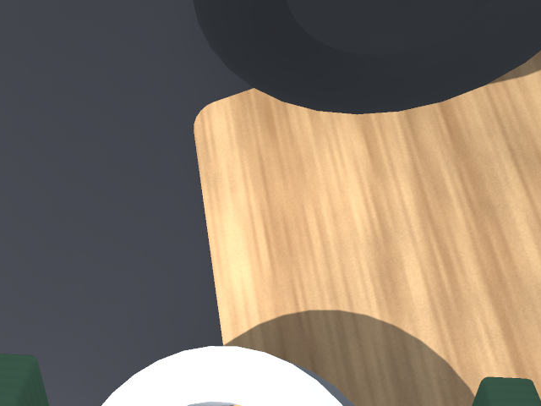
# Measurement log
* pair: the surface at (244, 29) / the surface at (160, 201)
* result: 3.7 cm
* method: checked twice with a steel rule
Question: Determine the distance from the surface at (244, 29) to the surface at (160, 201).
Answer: 3.7 cm

